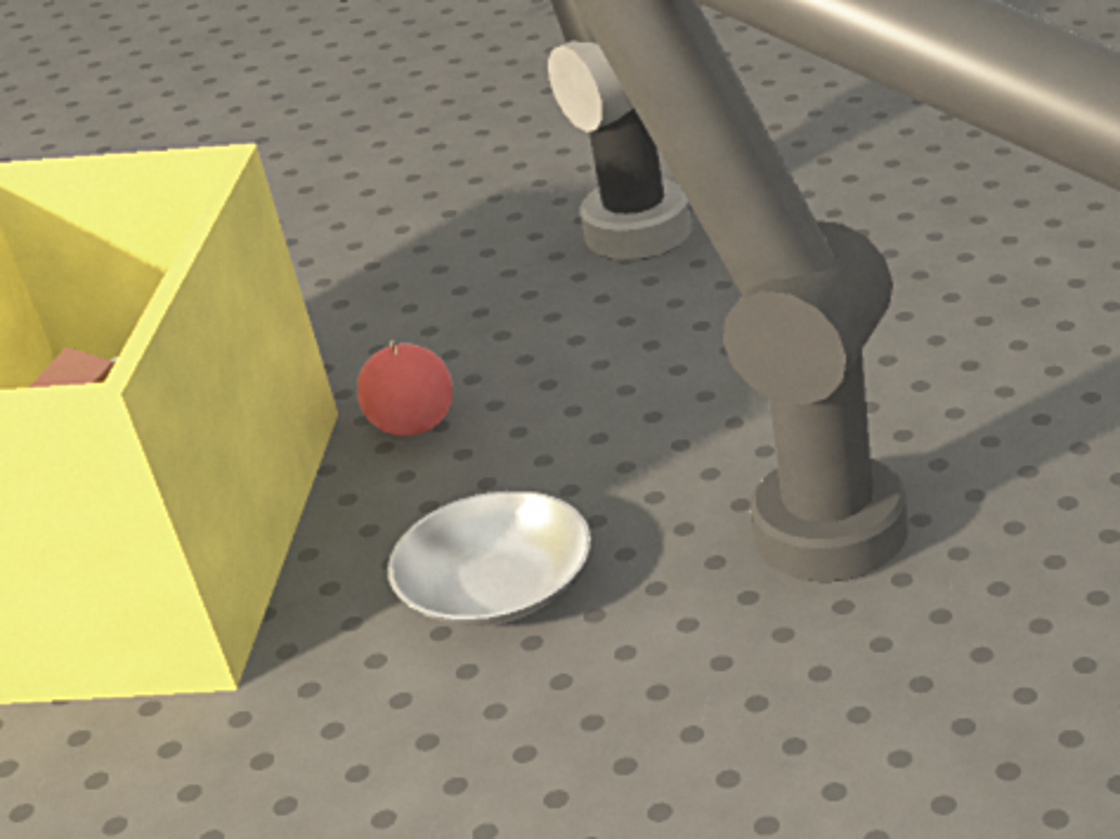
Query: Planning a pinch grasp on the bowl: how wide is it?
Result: 0.13 metres
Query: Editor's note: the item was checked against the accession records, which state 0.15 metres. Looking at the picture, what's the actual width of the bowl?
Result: 0.15 metres
